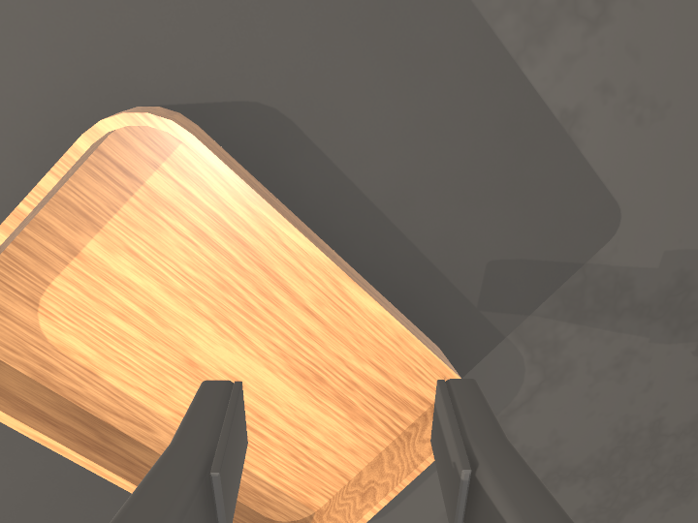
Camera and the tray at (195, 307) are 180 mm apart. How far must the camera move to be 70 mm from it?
110 mm.
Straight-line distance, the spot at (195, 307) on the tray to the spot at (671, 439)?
238 mm.
